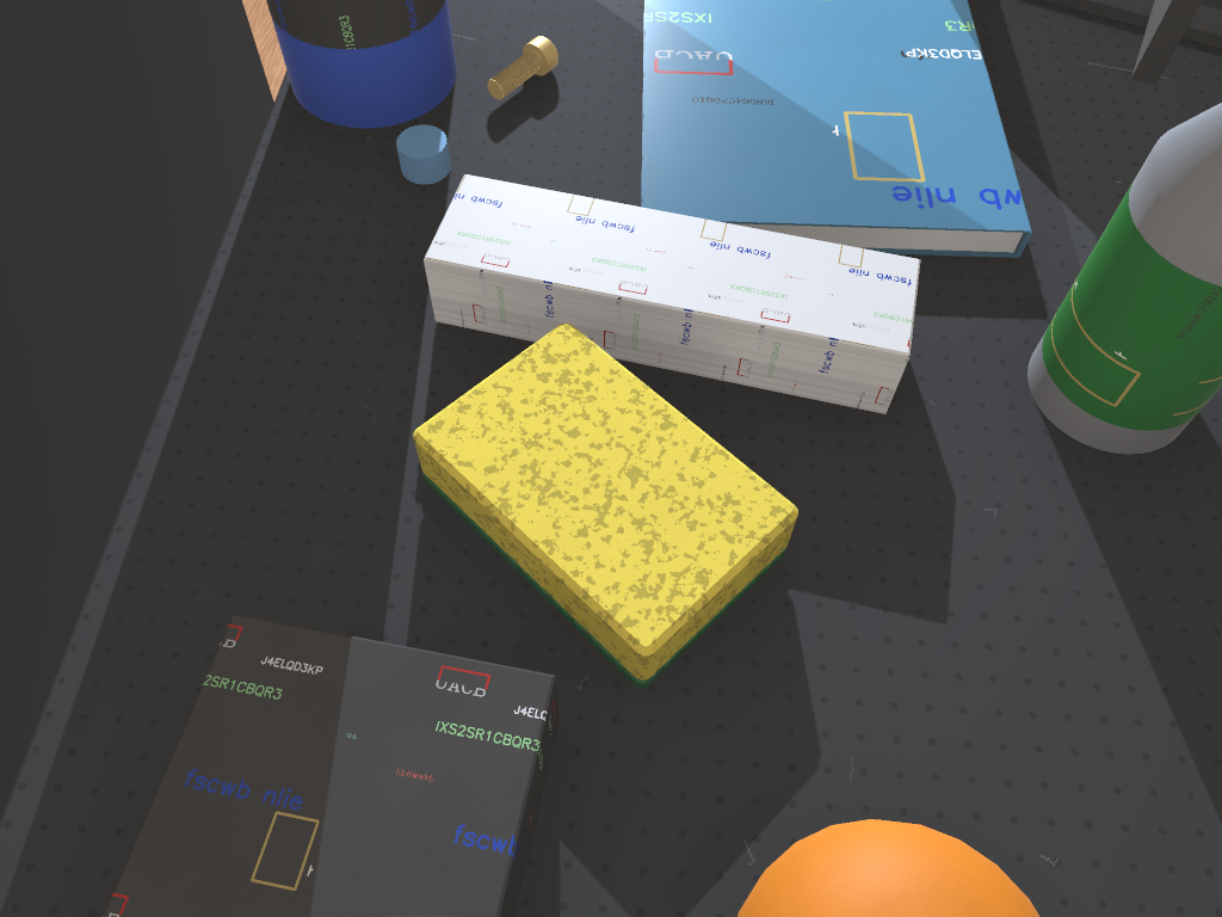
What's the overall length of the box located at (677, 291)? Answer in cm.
17.2 cm.

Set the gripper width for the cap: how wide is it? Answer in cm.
2 cm.

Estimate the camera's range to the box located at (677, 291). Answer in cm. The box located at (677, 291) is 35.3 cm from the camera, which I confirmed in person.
35.3 cm.

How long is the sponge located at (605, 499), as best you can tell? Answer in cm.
10.9 cm.

